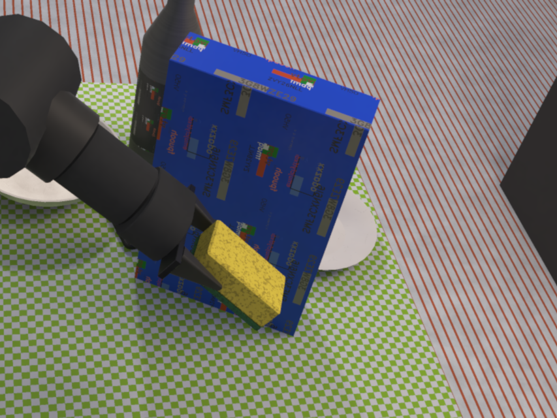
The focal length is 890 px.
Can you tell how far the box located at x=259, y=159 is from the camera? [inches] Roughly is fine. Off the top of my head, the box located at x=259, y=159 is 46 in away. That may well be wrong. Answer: 34 in
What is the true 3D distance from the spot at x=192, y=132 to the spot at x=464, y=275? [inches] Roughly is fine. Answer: 57 in
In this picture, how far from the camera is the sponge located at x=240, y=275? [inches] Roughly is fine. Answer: 31 in
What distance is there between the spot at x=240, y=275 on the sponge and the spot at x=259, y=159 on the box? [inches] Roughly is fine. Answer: 6 in
